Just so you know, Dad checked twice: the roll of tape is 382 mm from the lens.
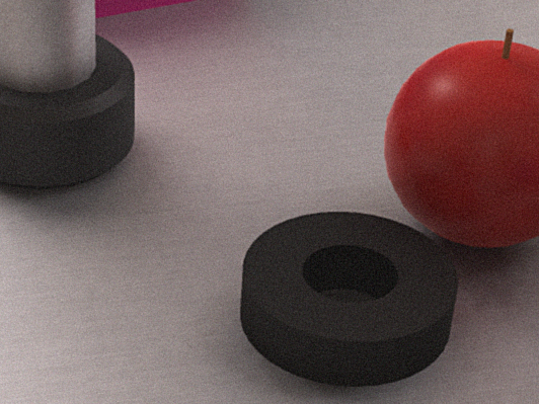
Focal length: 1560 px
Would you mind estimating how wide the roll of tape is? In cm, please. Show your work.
Depth: about 38.2 cm (your figure)
Opposite edges: (241, 287), (453, 310)
Size in the image = sqrt((453 - 241)^2 + (310 - 287)^2) = 213 px
Real size = depth * size in the image / focal length = 38.2 * 213 / 1560 = 5.2 cm
